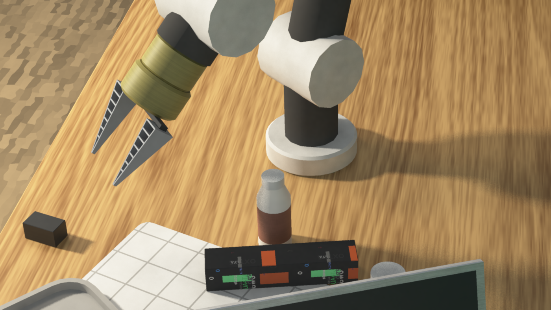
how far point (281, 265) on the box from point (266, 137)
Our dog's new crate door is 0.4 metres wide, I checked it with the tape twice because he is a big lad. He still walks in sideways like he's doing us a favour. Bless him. 0.3 metres
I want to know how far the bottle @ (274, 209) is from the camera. 1.5 metres
